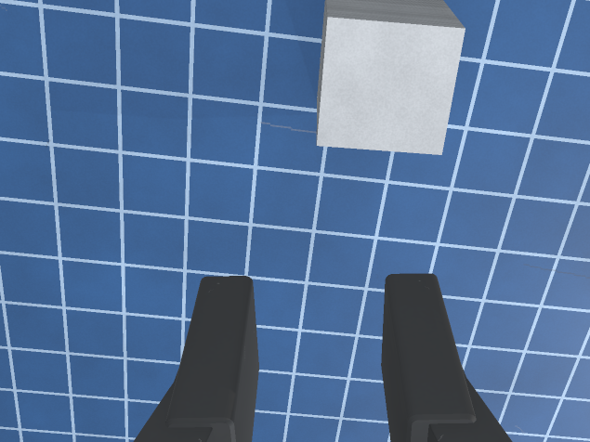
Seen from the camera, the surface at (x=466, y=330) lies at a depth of 34 centimeters.
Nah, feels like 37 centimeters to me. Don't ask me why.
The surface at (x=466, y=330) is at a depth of 34 centimeters.
